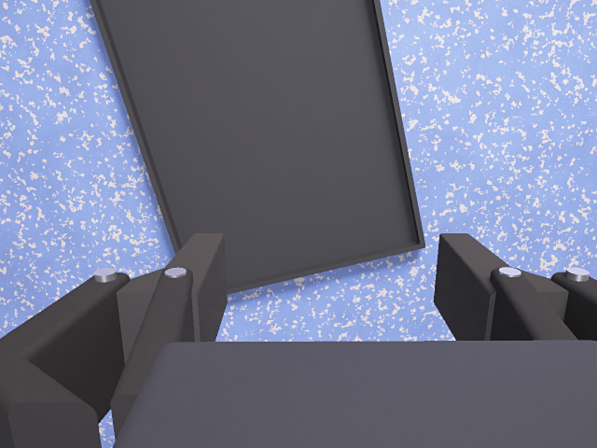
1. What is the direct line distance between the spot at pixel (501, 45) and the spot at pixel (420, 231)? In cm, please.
15.9 centimeters.
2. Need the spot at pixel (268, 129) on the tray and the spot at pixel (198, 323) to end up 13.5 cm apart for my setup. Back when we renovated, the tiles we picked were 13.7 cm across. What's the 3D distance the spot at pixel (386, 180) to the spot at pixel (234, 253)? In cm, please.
14.3 centimeters.
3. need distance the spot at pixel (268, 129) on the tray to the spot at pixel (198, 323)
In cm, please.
30.4 centimeters.
